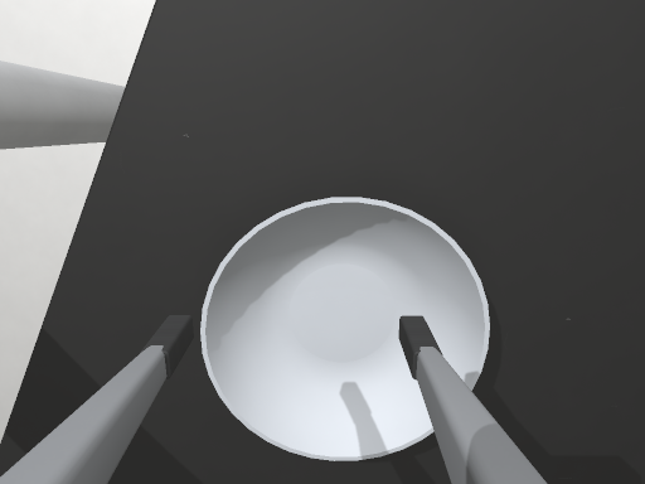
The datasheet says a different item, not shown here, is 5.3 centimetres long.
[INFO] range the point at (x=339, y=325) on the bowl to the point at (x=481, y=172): 13.9 centimetres
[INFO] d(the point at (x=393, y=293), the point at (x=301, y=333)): 7 centimetres
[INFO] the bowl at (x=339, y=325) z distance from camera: 30.2 centimetres
